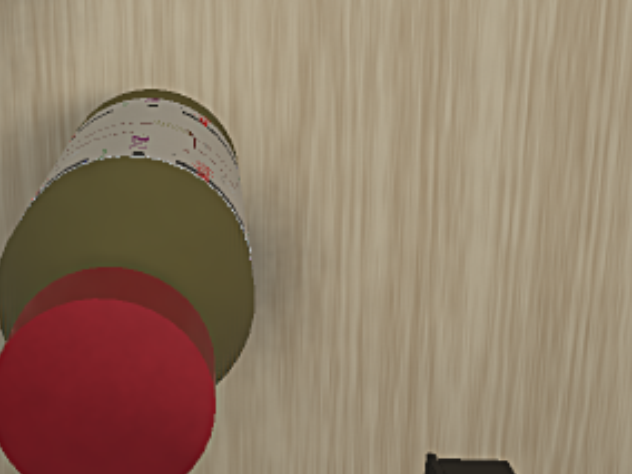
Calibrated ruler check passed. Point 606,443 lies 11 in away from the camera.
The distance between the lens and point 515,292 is 10 in.
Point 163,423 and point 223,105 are 5 in apart.
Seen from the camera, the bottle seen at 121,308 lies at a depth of 5 in.
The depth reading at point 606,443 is 11 in.
